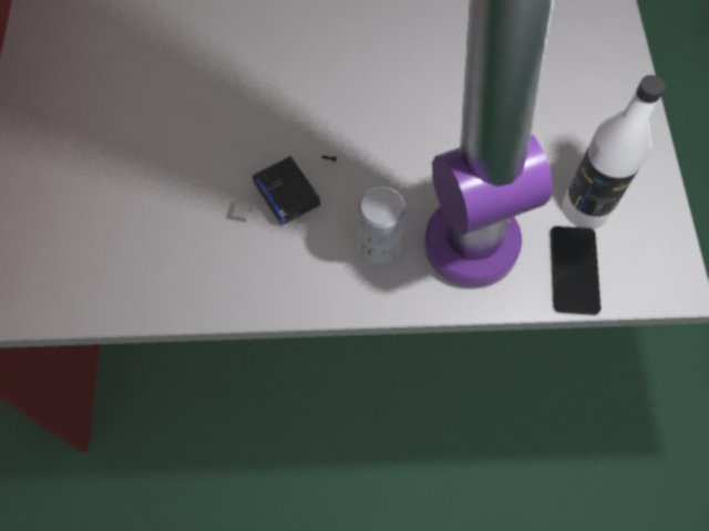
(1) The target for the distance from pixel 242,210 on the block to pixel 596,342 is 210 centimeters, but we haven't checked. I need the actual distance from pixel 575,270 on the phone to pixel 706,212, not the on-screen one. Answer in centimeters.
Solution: 102.2 centimetres
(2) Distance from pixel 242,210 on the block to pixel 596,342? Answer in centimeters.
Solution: 102.2 centimetres
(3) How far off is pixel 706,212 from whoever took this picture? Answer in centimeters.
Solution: 199.3 centimetres
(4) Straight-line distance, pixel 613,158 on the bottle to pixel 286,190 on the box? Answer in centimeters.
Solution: 48 centimetres
